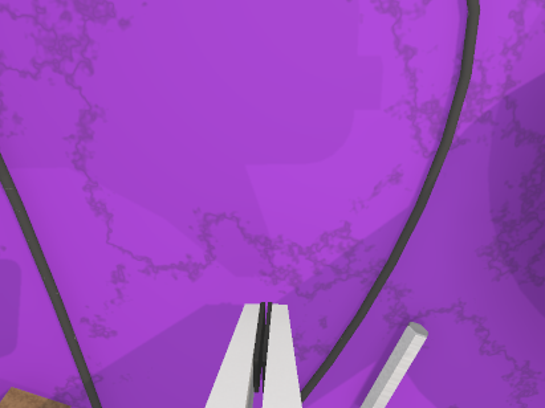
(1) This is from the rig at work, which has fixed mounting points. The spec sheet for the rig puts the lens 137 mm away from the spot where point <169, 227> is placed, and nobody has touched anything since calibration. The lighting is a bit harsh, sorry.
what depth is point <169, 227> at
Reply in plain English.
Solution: Depth: 137 mm.
